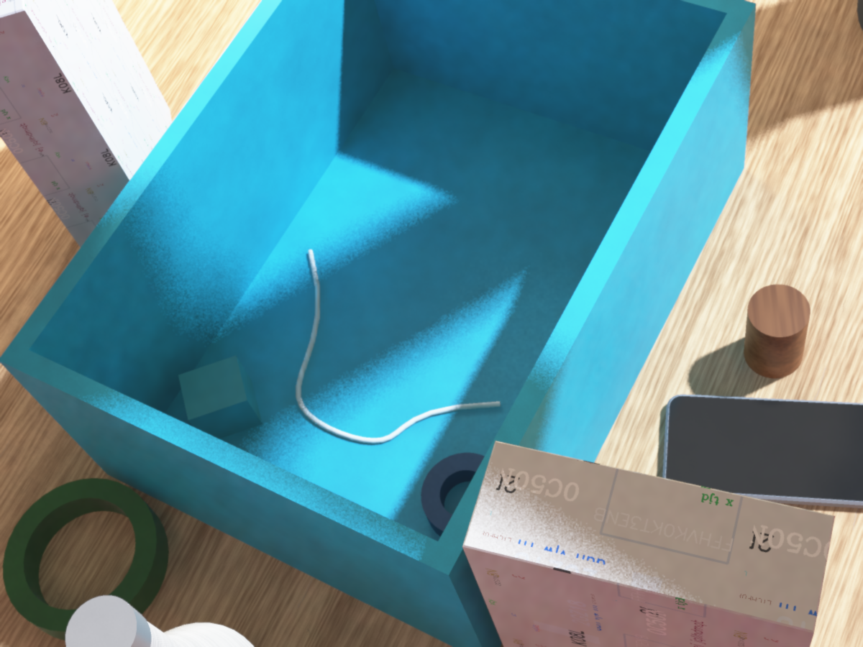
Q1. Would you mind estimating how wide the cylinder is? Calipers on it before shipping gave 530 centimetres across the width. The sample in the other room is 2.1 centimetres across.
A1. It looks closer to 3.7 centimetres, so I'd double-check that 530 centimetres.

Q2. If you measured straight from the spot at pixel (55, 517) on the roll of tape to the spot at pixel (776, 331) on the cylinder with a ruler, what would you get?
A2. 48.7 centimetres

